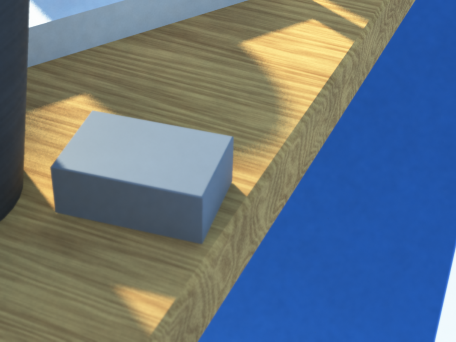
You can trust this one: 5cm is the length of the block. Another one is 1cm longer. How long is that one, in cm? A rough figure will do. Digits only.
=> 6
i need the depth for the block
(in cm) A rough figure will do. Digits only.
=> 27
